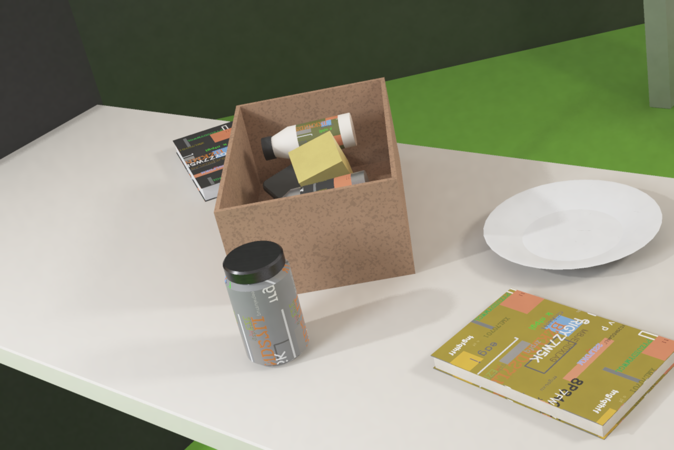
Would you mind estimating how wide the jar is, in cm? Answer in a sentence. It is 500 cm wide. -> 500 cm can't be right. It looks like about 6.5 cm.
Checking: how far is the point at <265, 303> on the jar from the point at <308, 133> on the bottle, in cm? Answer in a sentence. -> My estimate is 35 cm.
